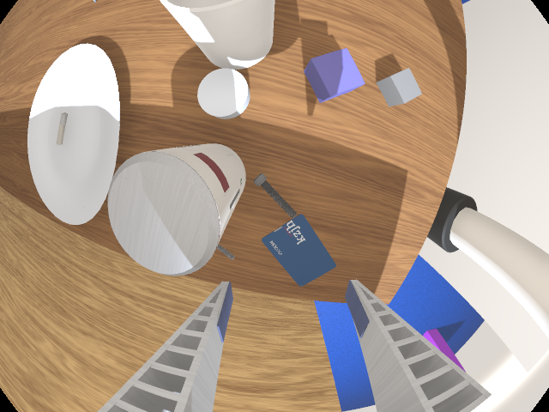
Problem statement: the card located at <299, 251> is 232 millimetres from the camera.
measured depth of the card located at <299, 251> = 232 millimetres
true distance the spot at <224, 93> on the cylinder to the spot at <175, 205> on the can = 123 millimetres
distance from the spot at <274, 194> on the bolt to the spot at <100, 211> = 240 millimetres
